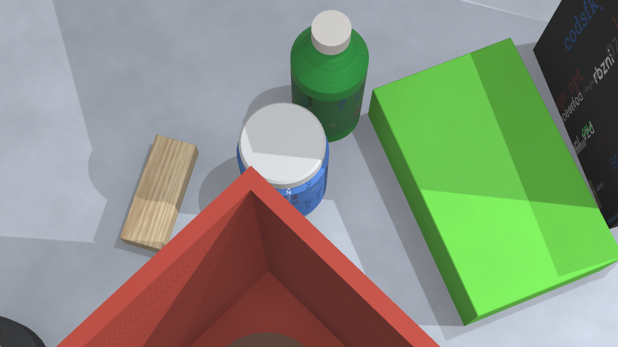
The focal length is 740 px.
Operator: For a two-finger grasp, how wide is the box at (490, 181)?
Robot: 13.8 centimetres
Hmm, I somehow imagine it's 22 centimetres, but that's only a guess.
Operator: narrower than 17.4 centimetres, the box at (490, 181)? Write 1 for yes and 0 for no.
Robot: 1
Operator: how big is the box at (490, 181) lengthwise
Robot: 21.5 centimetres
